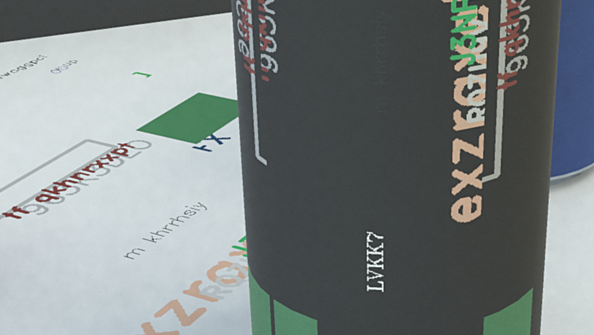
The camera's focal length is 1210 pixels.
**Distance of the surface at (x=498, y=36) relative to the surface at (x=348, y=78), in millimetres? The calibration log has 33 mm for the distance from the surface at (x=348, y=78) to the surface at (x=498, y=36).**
33 mm

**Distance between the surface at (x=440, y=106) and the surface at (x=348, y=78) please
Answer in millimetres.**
about 21 mm

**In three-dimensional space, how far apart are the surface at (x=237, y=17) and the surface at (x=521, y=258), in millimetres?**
about 88 mm

